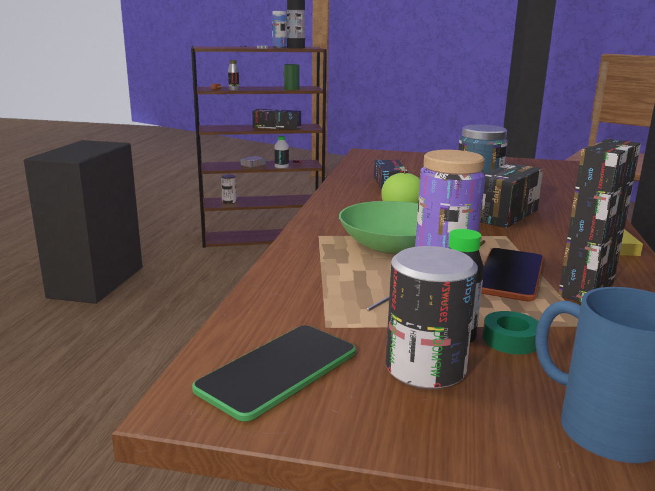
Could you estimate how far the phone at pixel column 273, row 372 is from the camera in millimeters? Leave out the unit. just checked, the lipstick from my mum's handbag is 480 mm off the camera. 551
